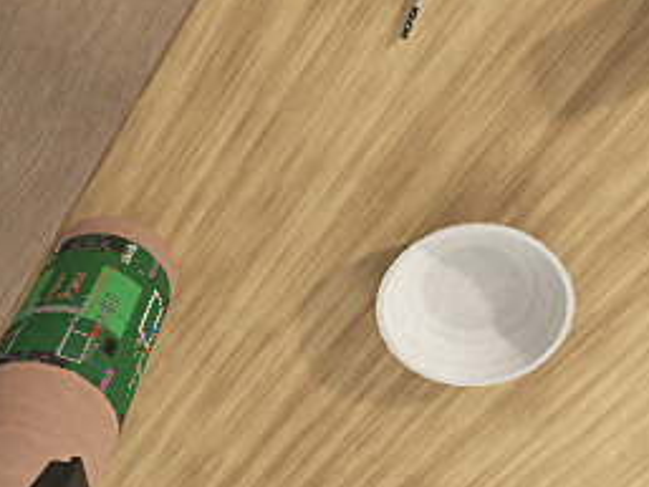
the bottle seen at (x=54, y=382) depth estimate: 0.328 metres
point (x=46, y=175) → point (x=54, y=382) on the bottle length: 1.181 metres
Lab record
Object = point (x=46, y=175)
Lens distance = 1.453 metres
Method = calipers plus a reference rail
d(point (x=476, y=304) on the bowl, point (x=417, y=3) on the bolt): 0.143 metres
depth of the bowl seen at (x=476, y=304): 0.426 metres
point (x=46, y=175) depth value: 1.453 metres
